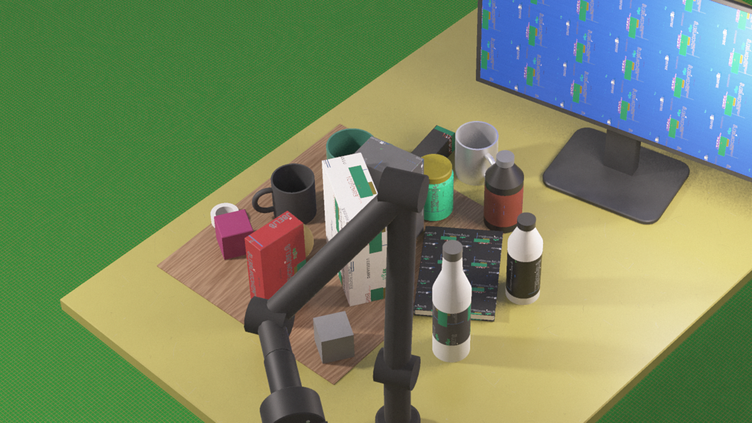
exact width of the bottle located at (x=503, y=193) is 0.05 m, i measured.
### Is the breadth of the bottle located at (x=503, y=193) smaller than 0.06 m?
Yes.

